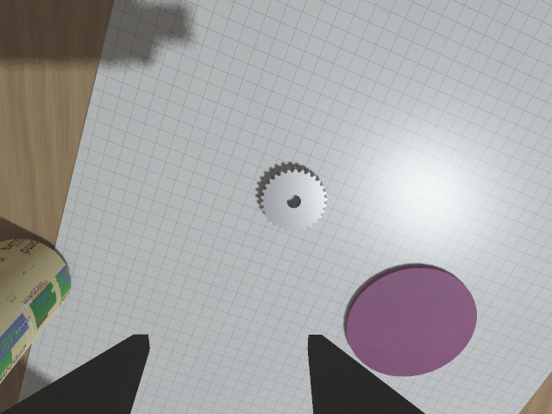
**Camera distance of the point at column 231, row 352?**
29.6 cm

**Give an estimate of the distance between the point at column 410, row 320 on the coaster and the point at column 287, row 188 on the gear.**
12.5 cm

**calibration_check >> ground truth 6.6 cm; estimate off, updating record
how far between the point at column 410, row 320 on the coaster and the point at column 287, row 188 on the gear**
6.6 cm

